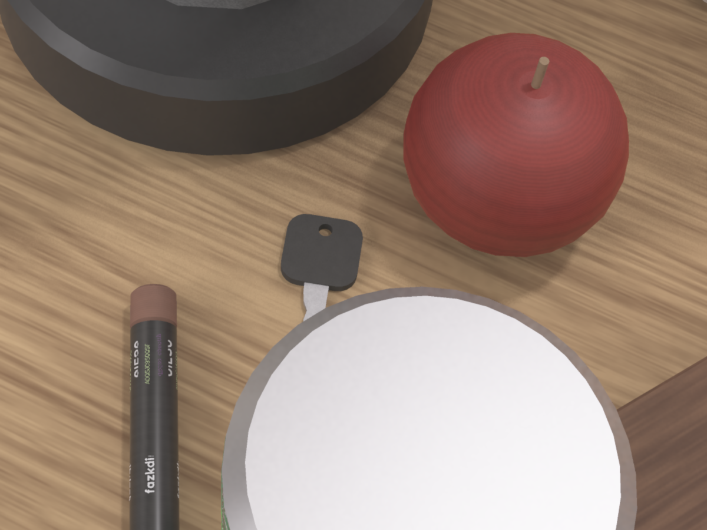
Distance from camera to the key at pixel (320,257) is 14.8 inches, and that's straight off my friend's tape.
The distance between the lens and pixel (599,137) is 13.6 inches.
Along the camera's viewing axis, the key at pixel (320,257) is 14.8 inches out.
